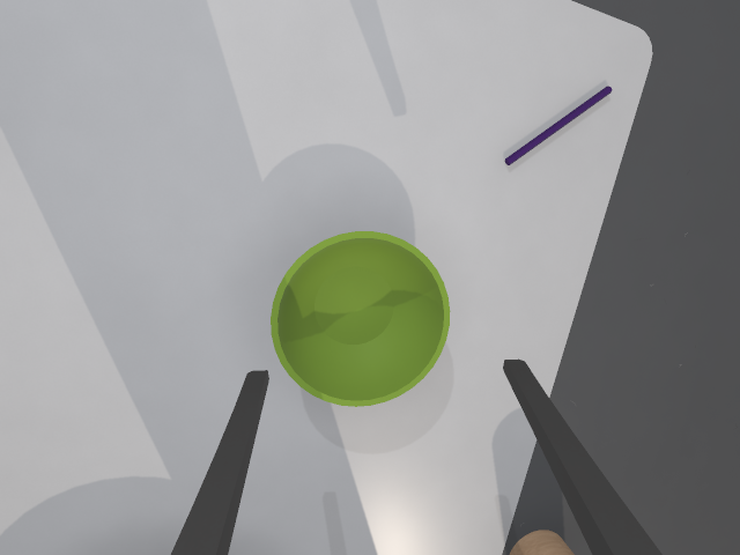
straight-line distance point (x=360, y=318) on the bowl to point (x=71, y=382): 14.7cm
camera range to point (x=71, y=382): 19.2cm
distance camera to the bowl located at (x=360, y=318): 20.8cm
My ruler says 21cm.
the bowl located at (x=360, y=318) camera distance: 21cm
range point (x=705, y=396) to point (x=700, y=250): 10.3cm
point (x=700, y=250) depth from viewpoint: 24.6cm
